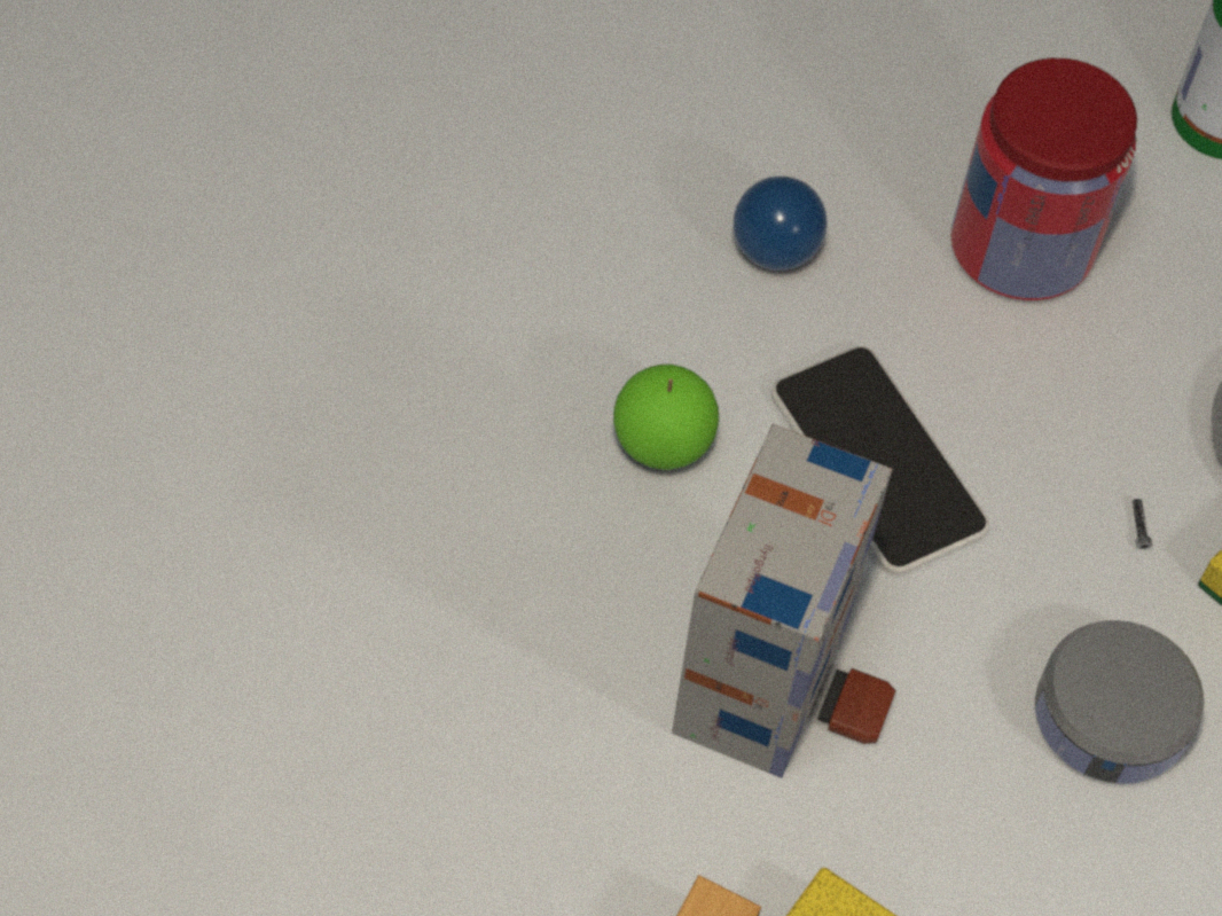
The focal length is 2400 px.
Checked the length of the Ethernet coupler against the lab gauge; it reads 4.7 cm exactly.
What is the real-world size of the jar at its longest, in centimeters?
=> approx. 14.7 cm
